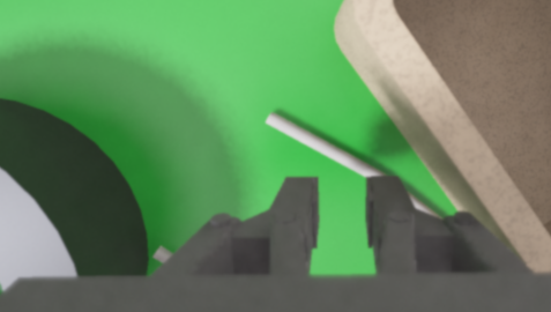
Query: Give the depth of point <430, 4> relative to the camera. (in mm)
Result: 152 millimeters
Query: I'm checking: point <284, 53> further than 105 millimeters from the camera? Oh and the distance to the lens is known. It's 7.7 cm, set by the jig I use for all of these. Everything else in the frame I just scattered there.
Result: No
